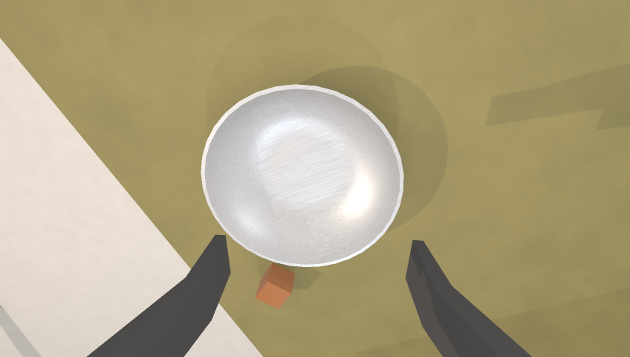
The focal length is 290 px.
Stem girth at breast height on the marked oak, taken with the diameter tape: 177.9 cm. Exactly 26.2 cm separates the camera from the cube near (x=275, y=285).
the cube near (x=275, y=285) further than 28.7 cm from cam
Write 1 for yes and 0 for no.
0
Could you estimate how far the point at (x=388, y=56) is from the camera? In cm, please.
19.8 cm
